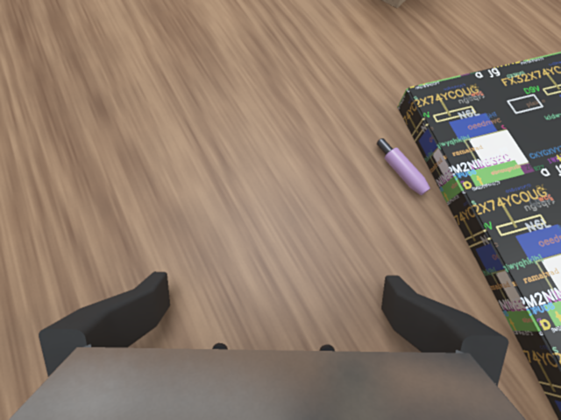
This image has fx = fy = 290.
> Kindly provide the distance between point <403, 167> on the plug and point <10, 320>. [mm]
228 millimeters.
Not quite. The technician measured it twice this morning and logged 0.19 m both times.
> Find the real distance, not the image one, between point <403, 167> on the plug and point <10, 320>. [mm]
190 millimeters.
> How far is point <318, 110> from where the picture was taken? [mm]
163 millimeters.
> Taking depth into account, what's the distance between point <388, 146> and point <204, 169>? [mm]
94 millimeters.
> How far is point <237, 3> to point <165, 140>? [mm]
114 millimeters.
